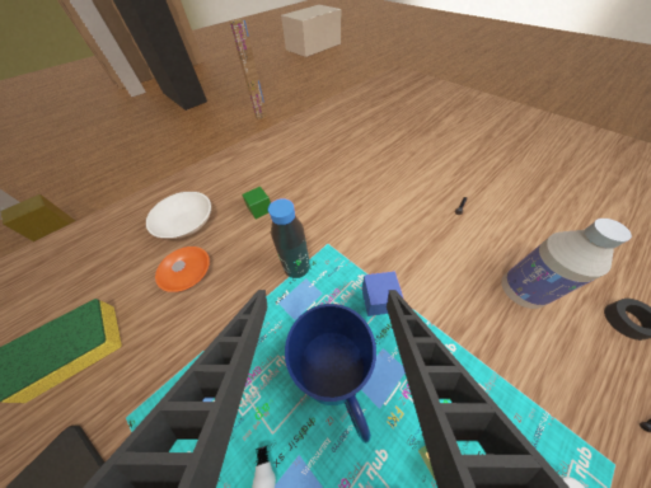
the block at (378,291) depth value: 32.1 centimetres
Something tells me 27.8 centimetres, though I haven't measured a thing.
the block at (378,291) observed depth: 32.1 centimetres
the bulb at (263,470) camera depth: 24.2 centimetres
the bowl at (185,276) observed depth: 39.3 centimetres
